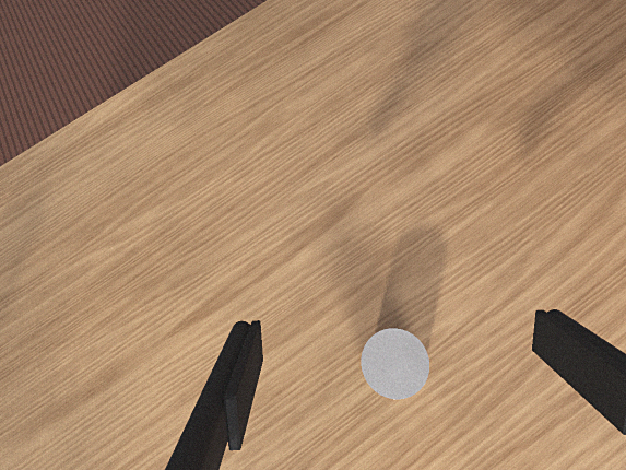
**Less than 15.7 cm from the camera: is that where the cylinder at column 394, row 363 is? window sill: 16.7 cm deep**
yes

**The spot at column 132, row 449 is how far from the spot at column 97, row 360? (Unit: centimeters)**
5

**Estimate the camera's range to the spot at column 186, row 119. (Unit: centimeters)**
25.8

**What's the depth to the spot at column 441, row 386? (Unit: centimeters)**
16

